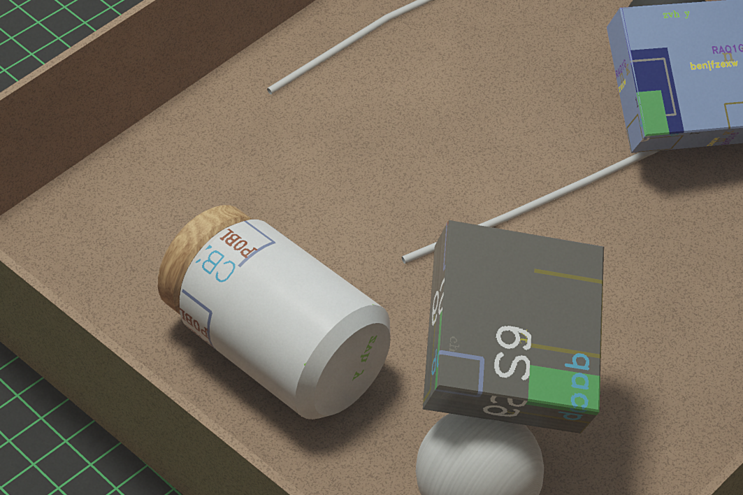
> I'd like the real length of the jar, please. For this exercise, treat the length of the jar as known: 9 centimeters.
9 centimeters end to end.
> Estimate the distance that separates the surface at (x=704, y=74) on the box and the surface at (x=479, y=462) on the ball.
It comes to 21.1 centimeters.
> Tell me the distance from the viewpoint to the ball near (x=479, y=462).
64.4 centimeters.
